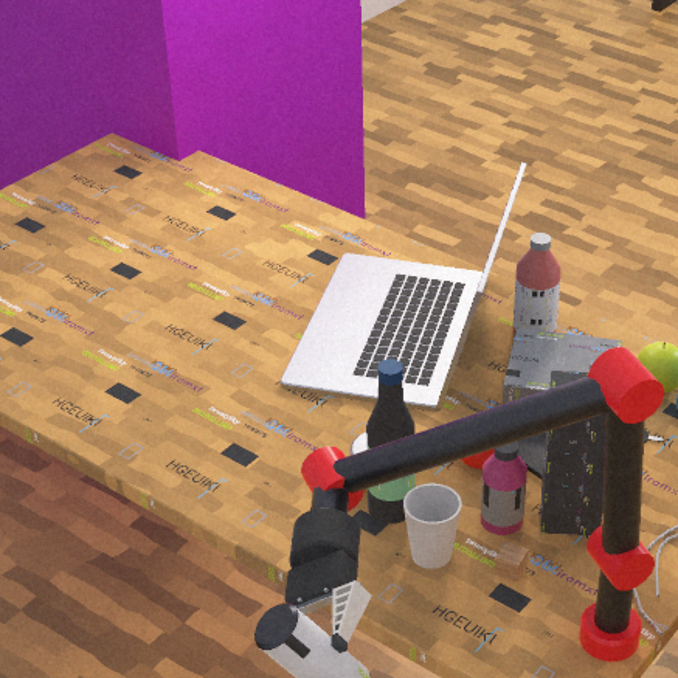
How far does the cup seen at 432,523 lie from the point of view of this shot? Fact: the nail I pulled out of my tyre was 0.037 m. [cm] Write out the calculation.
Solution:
Physical size ≈ 10.3 cm
Endpoints: (432, 484), (432, 568)
Size in the image = 568 − 484 = 84 px
Focal length ≈ 1420 px
Distance from the camera = focal length × physical size ÷ size in the image = 1420 × 10.3 ÷ 84 = 174.1 cm
